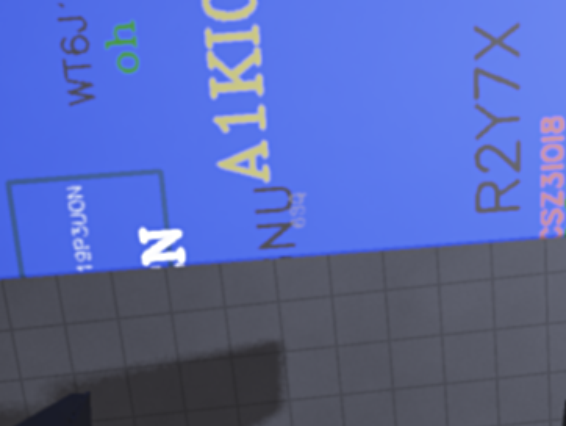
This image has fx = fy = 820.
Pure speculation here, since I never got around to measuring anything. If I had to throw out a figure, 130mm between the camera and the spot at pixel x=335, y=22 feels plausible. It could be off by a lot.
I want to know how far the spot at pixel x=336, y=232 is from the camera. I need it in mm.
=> The z-distance from the camera to the spot at pixel x=336, y=232 is 160mm.
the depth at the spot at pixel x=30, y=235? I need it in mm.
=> The z-distance from the camera to the spot at pixel x=30, y=235 is 158mm.
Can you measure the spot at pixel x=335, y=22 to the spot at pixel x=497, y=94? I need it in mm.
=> Measured in 3D, the distance from the spot at pixel x=335, y=22 to the spot at pixel x=497, y=94 is 34mm.
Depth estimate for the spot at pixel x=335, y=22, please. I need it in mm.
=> Measured from the camera, the spot at pixel x=335, y=22 is 151mm away.
